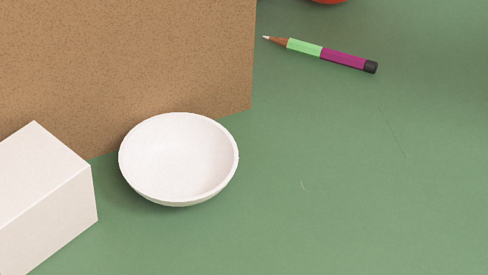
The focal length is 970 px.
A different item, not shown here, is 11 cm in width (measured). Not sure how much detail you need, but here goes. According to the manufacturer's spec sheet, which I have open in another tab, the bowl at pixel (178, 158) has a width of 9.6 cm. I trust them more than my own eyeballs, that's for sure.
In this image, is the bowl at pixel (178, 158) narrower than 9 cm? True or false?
false

